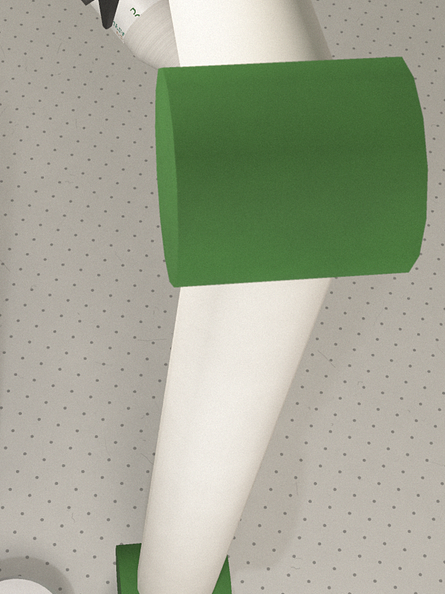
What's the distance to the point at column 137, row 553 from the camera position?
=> 105.9 centimetres
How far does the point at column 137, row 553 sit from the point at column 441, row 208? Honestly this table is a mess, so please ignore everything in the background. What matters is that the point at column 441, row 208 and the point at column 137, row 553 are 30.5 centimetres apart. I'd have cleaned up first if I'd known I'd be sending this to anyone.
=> 30.5 centimetres
